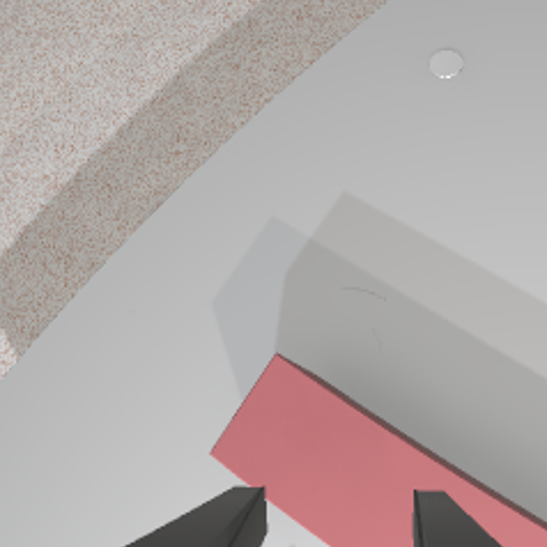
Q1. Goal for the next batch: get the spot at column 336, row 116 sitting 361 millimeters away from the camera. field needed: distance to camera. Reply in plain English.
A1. Relative to the camera, the spot at column 336, row 116 sits at a depth of 343 millimeters.

